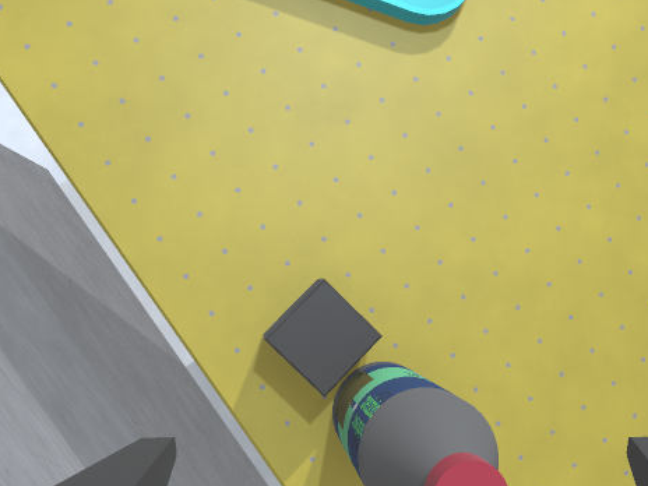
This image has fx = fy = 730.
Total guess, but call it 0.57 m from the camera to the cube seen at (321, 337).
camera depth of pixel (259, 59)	0.463 m.
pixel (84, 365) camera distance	0.706 m.
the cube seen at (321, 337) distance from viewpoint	0.411 m.
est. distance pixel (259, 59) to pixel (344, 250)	0.13 m.
